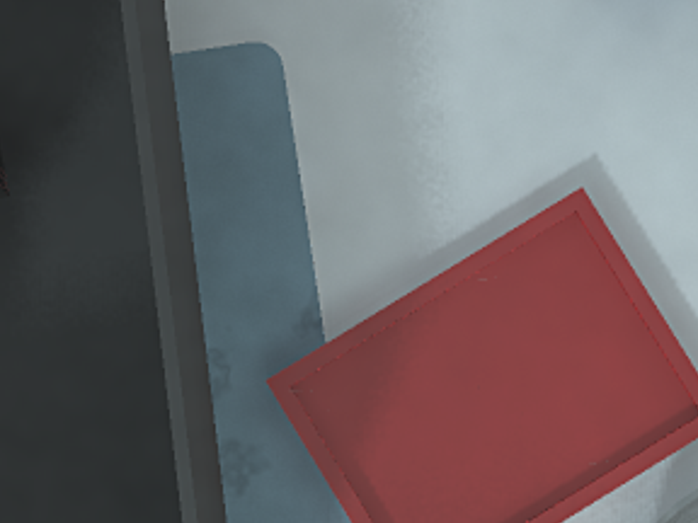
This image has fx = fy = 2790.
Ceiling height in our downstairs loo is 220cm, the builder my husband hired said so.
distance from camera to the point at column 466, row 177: 124cm
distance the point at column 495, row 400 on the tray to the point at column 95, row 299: 18cm
